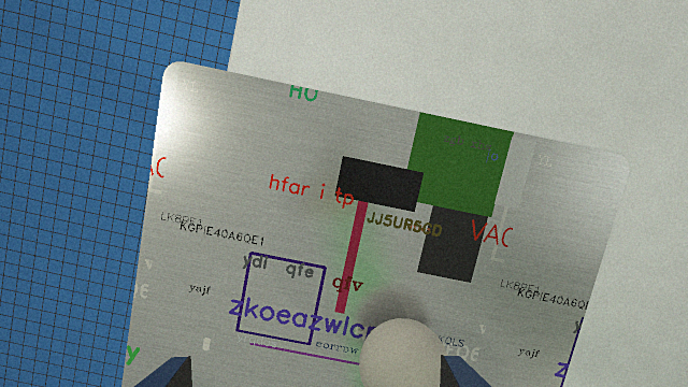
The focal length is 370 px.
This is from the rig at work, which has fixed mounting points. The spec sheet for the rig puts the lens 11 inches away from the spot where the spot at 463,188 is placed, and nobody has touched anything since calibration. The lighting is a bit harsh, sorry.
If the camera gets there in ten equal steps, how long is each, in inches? 1.1
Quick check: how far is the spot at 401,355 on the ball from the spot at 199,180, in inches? 7.5
